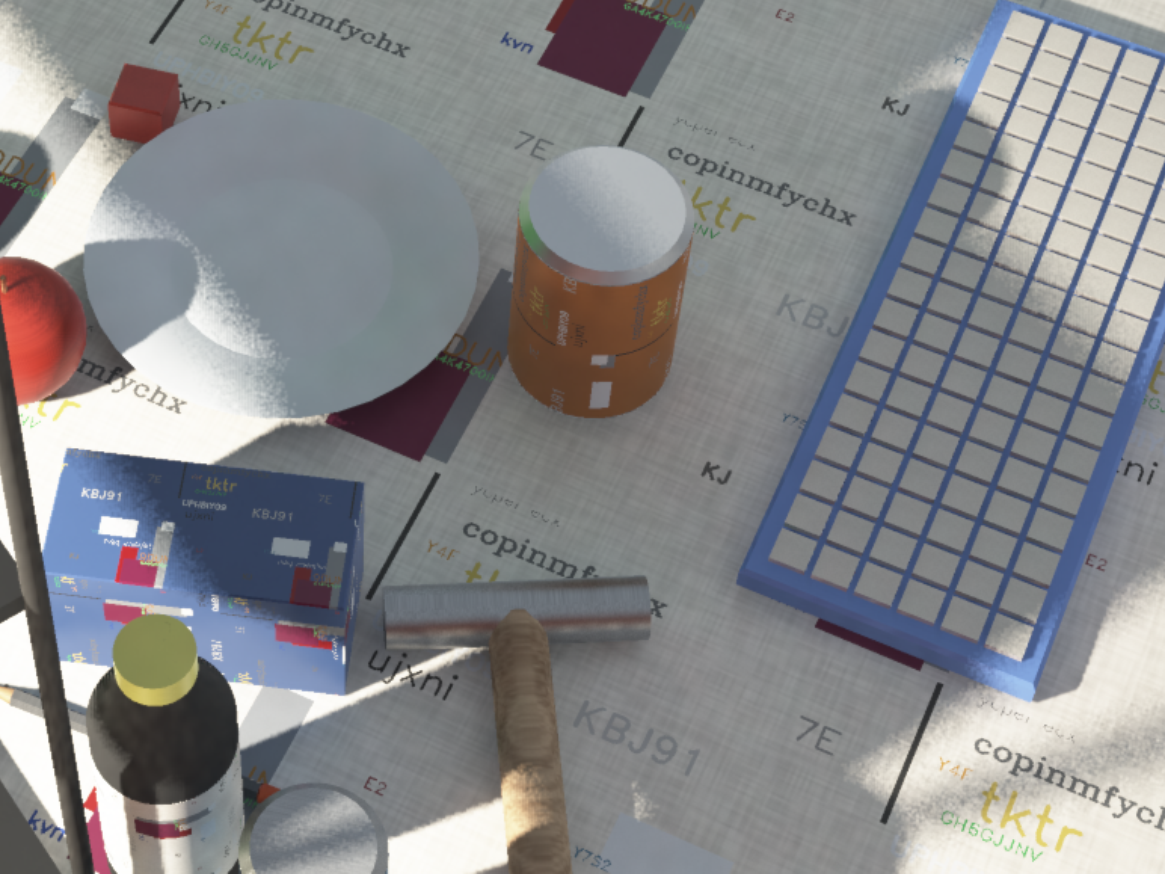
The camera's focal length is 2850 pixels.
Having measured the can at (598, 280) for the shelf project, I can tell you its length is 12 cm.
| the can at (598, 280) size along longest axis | 12 cm |
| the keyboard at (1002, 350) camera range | 121.7 cm |
